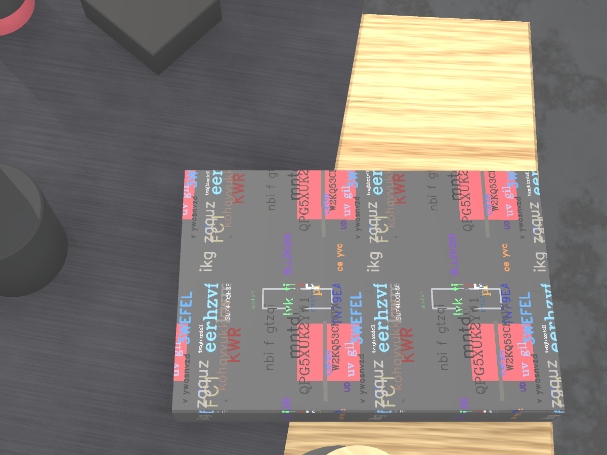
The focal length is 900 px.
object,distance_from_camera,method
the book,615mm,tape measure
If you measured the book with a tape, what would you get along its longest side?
257mm.

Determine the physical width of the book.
179mm.

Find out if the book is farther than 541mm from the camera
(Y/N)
Y.

